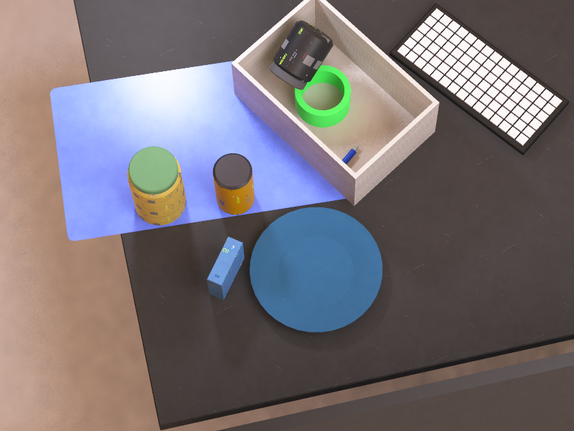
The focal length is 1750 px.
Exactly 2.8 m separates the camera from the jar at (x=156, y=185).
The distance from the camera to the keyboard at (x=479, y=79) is 3 m.
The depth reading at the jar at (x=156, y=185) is 2.8 m.
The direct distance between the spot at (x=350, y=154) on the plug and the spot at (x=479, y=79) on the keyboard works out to 0.3 m.
